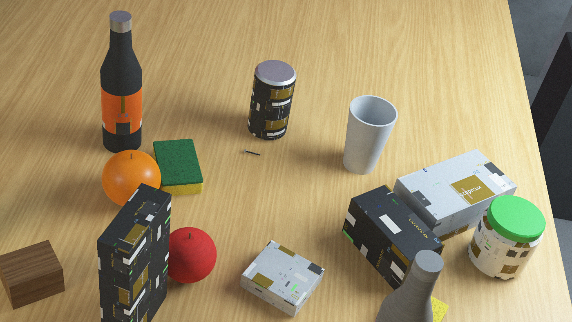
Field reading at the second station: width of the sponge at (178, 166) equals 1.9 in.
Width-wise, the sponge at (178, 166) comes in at 1.9 in.
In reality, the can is 2.1 in wide.
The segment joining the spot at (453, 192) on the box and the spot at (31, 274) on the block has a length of 19.2 in.
